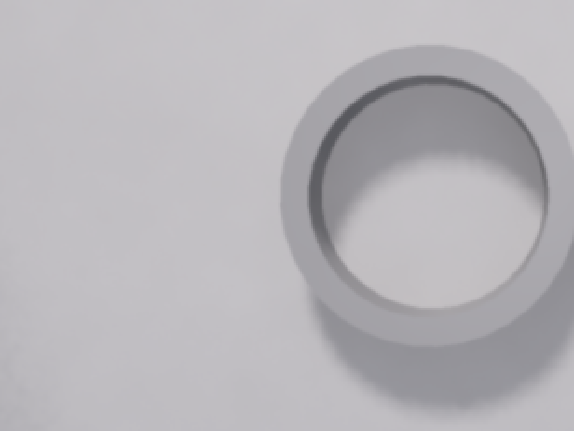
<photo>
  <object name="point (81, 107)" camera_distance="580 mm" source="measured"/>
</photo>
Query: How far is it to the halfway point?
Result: 290 mm
